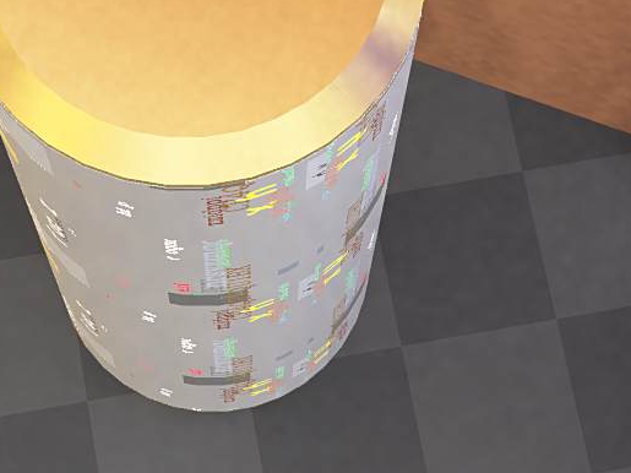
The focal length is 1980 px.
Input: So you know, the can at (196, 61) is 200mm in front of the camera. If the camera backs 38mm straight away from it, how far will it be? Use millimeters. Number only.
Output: 238
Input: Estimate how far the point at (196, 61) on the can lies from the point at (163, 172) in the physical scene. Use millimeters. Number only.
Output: 12
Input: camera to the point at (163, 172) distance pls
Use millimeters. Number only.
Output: 200
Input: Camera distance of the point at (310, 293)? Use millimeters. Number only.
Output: 259
